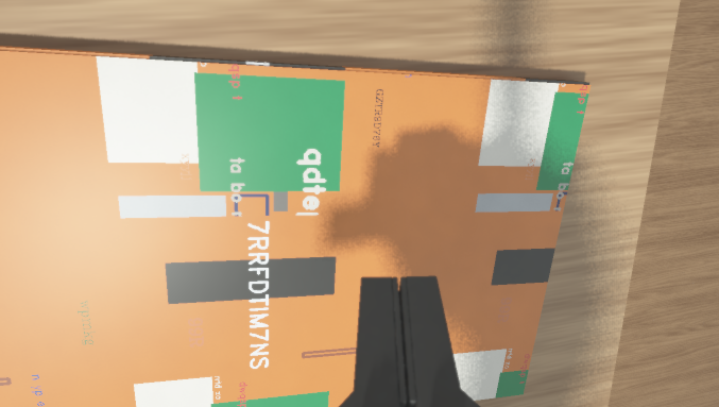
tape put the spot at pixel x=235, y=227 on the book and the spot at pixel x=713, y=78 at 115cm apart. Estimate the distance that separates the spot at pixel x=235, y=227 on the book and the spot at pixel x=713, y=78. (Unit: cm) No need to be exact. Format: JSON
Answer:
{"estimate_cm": 115}
